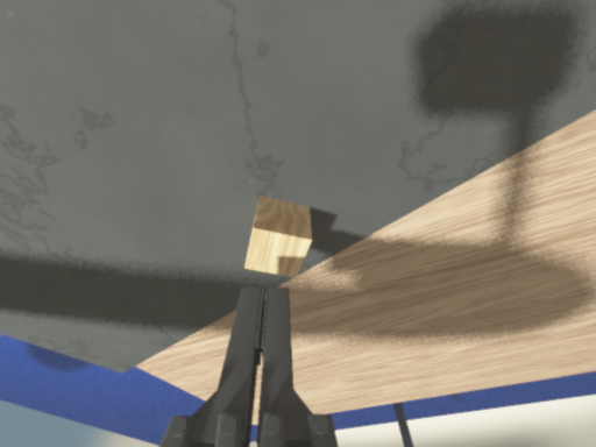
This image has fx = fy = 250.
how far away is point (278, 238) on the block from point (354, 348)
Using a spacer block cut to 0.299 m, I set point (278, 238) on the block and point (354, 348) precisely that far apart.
0.299 m
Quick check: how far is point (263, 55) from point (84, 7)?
0.102 m
